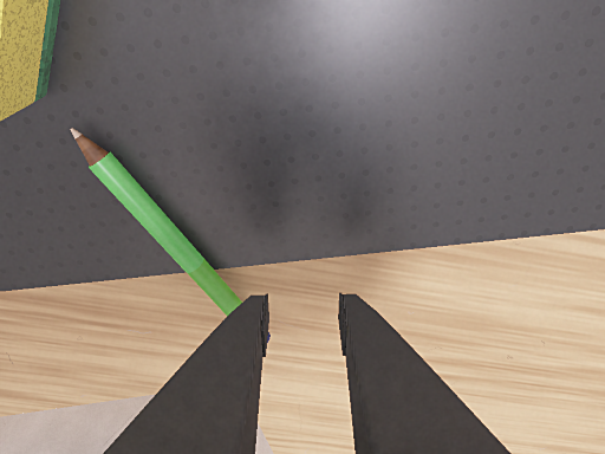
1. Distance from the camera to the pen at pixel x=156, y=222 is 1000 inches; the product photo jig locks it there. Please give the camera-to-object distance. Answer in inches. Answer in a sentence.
About 6.1 inches, going by the photo. Is 1000 inches a typo?
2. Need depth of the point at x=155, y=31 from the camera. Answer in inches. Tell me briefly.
Estimated at 4.9 inches.
